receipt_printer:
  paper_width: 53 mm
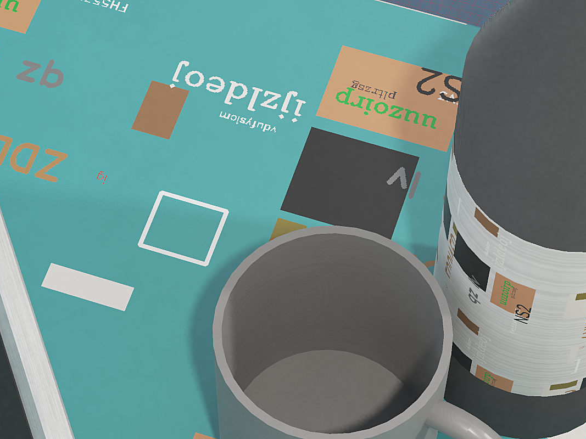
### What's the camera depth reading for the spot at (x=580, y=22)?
555 mm

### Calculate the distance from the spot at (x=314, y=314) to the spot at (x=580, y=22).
215 mm

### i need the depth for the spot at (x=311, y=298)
725 mm

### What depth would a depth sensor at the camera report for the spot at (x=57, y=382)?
762 mm

